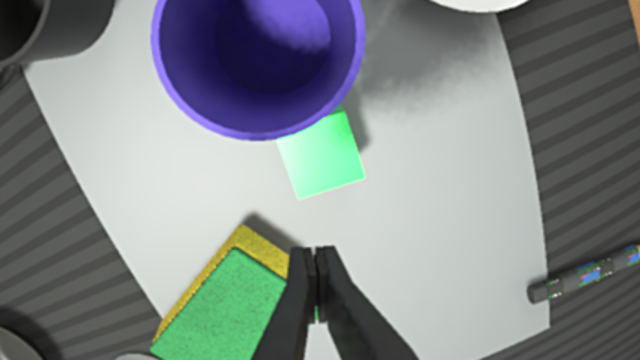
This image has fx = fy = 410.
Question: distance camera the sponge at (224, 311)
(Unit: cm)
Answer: 25.1 cm

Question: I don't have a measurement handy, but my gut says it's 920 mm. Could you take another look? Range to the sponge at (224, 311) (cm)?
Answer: 25.1 cm

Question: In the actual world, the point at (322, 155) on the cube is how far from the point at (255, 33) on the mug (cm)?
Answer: 8.2 cm

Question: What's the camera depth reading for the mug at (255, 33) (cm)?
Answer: 23 cm

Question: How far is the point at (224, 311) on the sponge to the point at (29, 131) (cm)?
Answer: 18.8 cm

